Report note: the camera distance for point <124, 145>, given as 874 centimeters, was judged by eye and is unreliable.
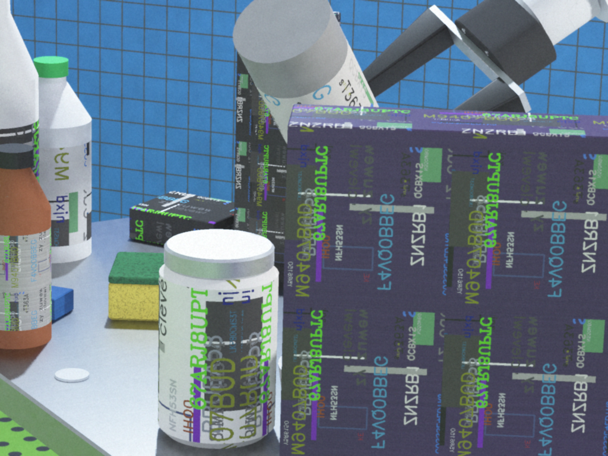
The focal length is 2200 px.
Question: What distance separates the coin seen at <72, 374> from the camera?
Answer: 164 centimeters

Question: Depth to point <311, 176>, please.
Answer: 126 centimeters

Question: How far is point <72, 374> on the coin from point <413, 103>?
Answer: 275 centimeters

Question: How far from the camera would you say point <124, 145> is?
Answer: 459 centimeters

